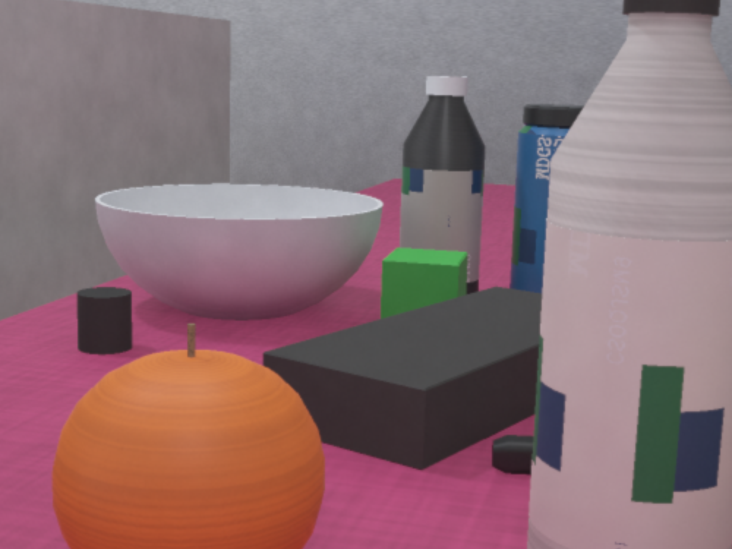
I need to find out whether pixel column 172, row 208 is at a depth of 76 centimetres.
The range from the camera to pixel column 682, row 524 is 34.8 centimetres.
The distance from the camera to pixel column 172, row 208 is 83.2 centimetres.
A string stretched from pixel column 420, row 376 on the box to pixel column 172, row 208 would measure 40.2 centimetres.
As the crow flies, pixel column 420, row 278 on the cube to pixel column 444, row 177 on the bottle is 11.7 centimetres.
